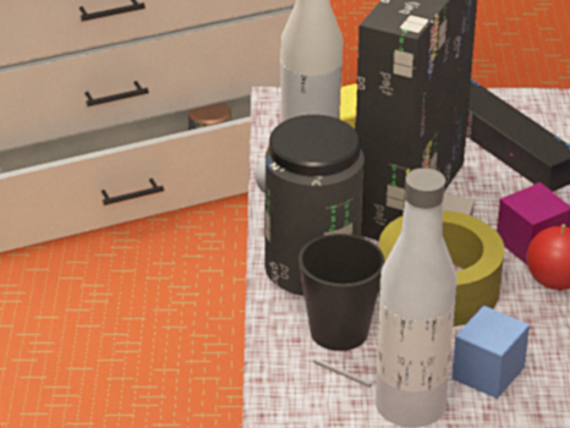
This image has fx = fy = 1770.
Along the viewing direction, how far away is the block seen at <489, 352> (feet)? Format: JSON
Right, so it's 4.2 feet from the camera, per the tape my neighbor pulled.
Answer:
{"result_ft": 4.2}
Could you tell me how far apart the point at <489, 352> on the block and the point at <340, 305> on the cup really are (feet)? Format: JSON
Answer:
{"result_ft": 0.4}
